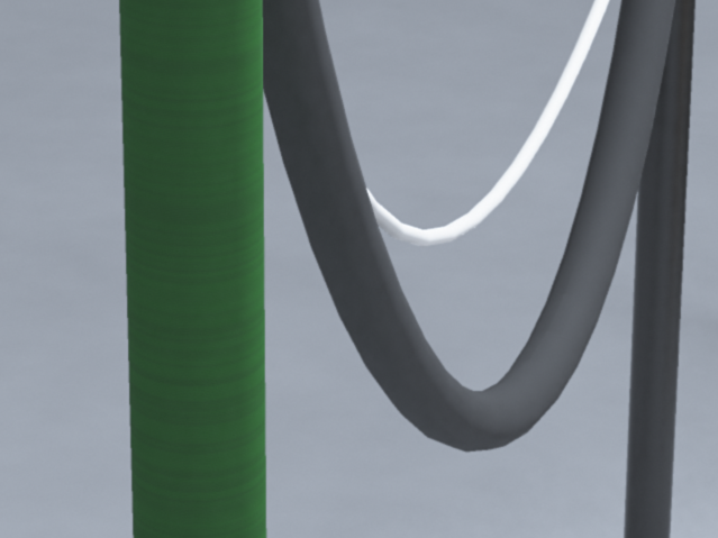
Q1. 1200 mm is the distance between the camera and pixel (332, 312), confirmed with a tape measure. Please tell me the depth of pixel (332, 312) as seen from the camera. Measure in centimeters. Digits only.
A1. 120

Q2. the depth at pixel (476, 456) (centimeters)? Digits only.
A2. 108.9

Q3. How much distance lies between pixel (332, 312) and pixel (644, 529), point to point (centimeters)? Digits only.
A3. 32

